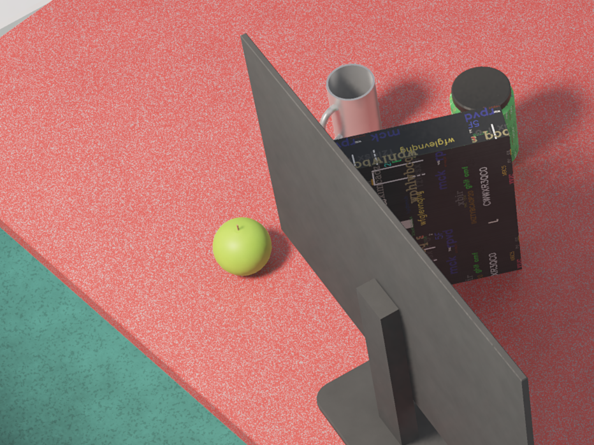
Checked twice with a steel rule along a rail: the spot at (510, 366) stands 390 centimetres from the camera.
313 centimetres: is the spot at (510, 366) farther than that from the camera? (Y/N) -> Y.
